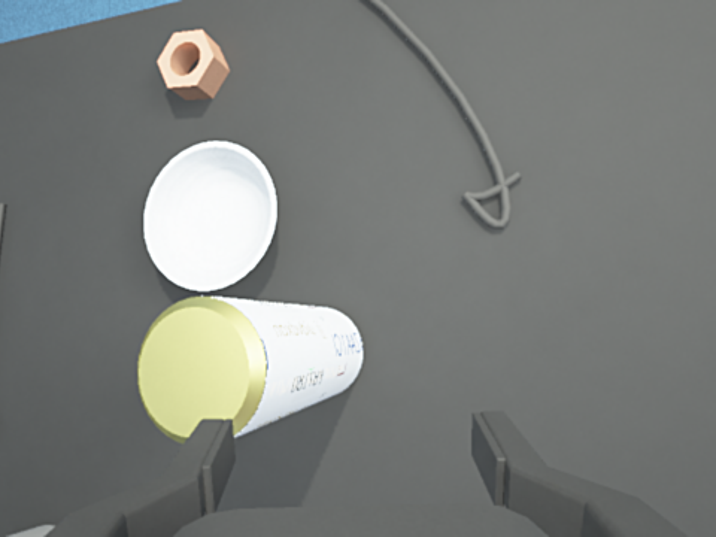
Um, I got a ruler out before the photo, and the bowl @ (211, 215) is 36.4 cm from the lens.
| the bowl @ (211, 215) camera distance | 36.4 cm. |
